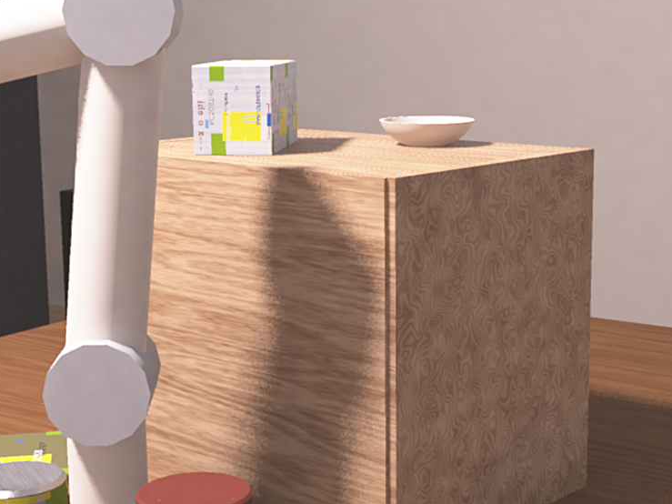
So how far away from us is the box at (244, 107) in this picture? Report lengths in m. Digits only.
1.089

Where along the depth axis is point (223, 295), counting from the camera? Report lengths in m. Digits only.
1.069

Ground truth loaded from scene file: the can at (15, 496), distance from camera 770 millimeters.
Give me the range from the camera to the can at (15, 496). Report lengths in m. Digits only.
0.77

